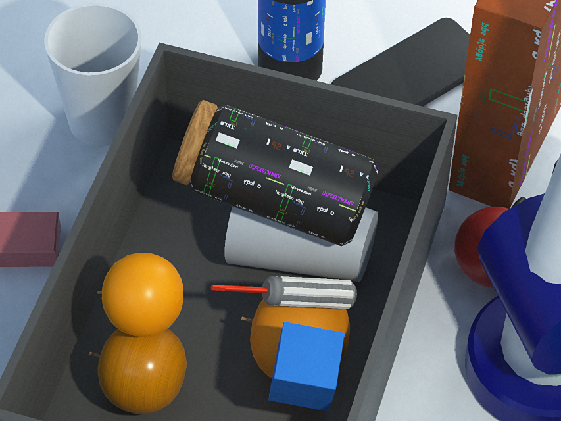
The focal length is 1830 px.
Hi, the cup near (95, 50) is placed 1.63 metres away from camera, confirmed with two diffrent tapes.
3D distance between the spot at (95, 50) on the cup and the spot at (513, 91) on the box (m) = 0.39
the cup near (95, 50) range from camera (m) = 1.63
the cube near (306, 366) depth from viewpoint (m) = 1.37
